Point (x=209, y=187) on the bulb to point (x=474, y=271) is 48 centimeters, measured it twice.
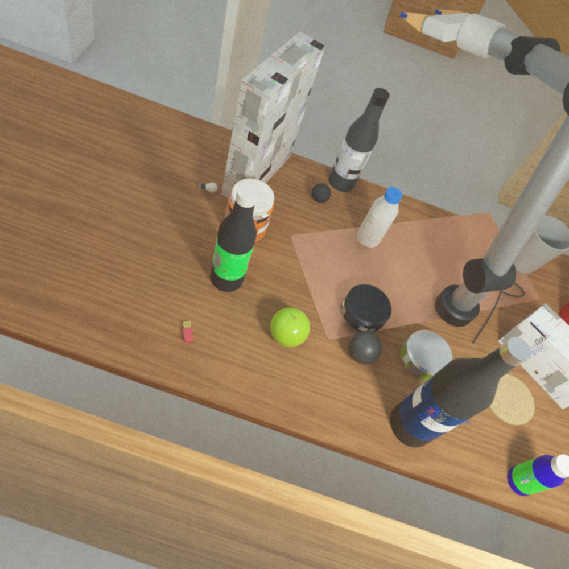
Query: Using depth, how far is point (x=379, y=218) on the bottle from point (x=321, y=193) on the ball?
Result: 13.2 centimeters.
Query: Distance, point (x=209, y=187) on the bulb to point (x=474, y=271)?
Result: 48 centimeters.
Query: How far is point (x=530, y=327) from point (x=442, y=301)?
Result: 14.5 centimeters.
